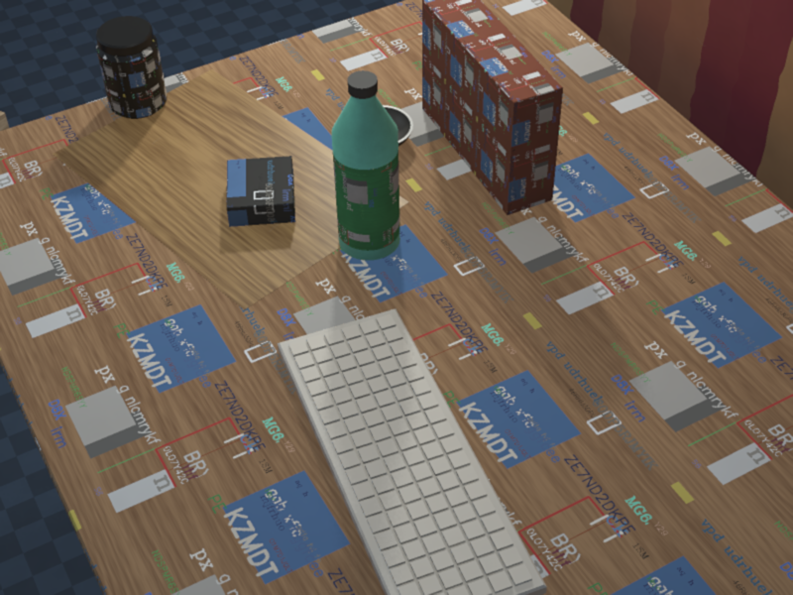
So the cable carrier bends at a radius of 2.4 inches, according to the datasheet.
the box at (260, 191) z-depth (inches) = 56.1
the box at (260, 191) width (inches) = 3
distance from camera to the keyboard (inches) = 46.3
